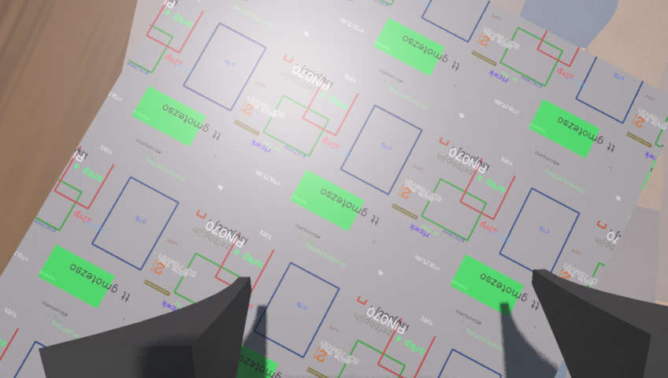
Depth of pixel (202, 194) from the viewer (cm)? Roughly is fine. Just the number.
16

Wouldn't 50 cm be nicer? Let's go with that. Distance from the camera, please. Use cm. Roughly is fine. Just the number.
16

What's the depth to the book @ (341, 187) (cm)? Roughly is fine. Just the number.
16

